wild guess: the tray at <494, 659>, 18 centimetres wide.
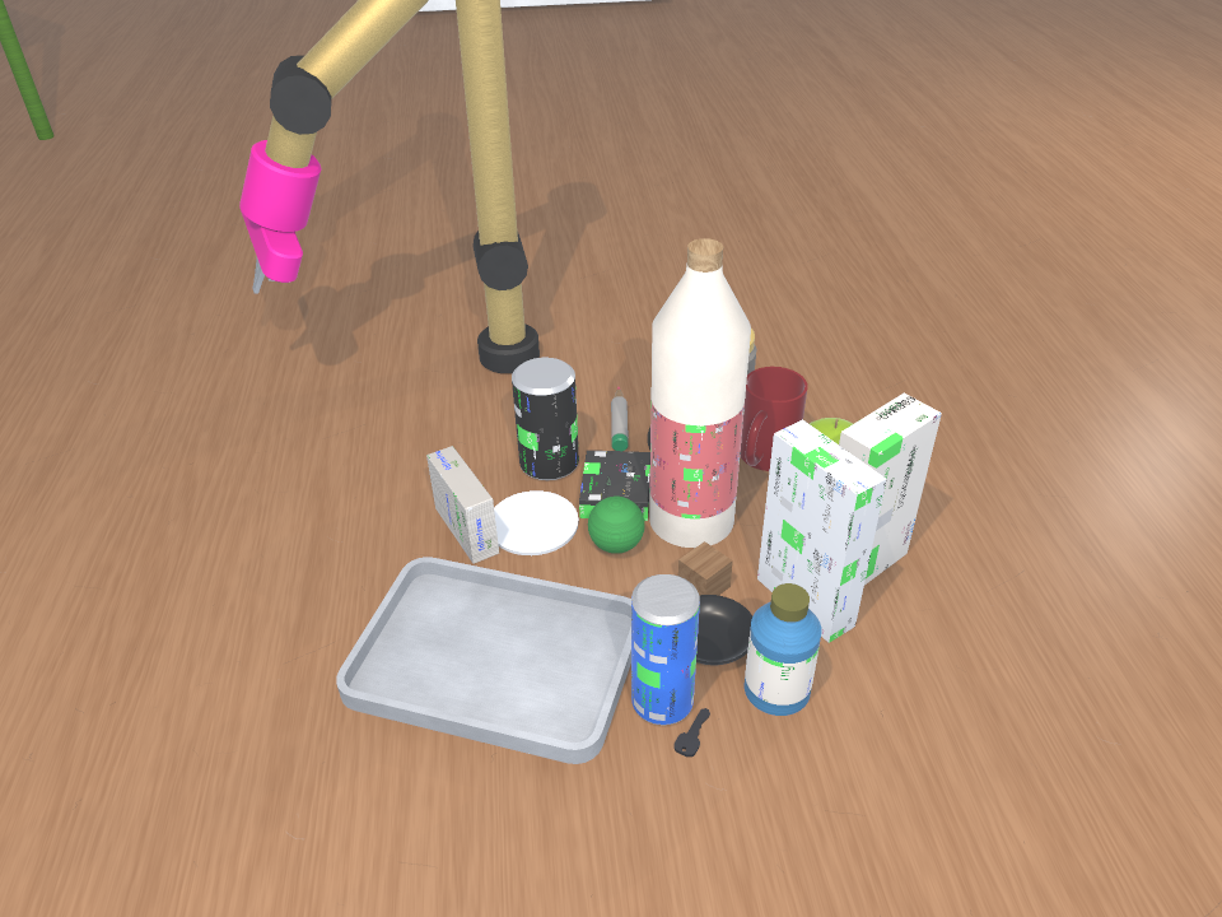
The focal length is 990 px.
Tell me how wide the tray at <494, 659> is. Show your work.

Depth ≈ 87.0 cm
Edge pixels: (368, 623), (621, 686)
Size in pixels = sqrt((621 - 368)^2 + (686 - 623)^2) = 261 px
True size = depth * size in pixels / focal length = 87.0 * 261 / 990 = 22.9 cm
